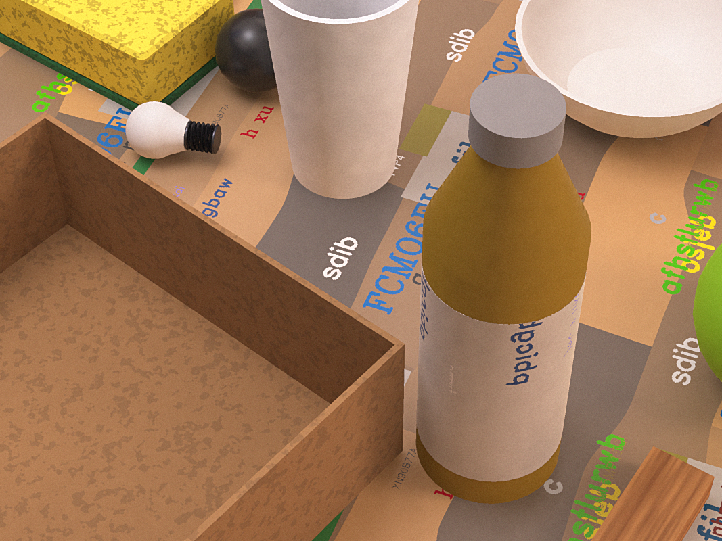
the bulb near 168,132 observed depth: 28 inches
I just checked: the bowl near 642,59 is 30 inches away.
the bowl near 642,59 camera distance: 30 inches
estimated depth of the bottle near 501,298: 20 inches
